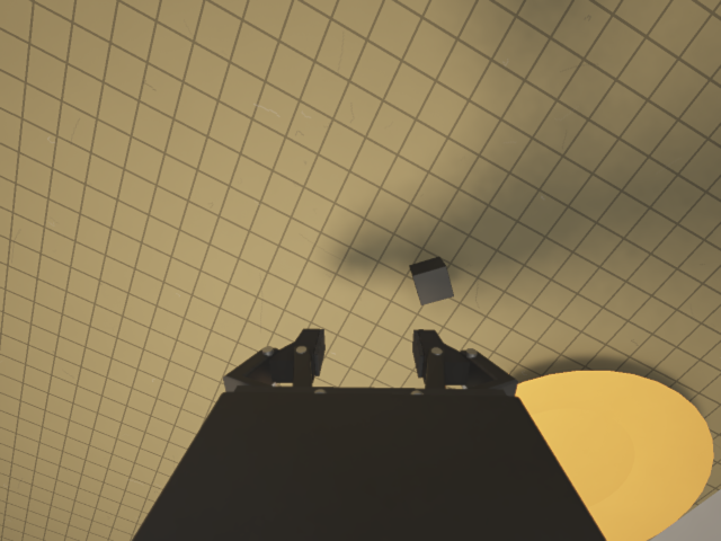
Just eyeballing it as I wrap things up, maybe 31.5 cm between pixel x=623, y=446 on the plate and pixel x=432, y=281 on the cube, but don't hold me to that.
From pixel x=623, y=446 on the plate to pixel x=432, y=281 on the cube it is 24.5 cm.
